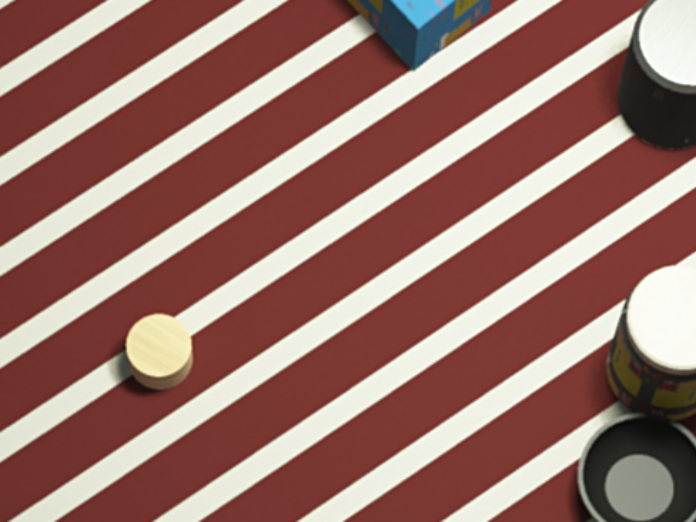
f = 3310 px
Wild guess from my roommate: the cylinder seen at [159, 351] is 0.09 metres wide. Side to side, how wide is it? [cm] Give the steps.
Distance ≈ 215.1 cm
Endpoints: (129, 355), (190, 348)
Apparent size = √((190 − 129)² + (355 − 348)²) = 61 px
Real size = distance × apparent size ÷ focal length = 215.1 × 61 ÷ 3310 = 4.0 cm
